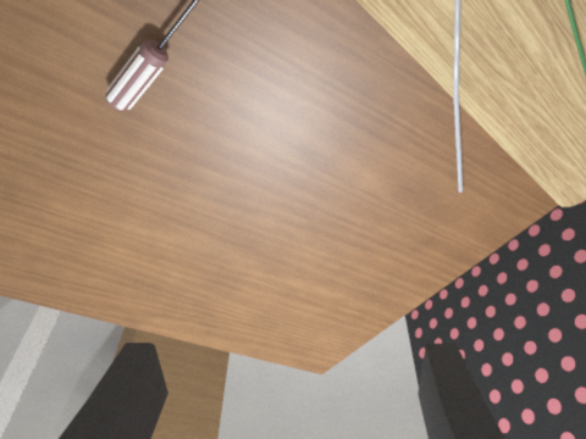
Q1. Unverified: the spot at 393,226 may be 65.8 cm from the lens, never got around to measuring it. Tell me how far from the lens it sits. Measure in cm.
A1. ~47.4 cm

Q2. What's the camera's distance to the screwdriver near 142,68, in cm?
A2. ~32.6 cm

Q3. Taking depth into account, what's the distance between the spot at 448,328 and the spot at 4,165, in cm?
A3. ~79.2 cm

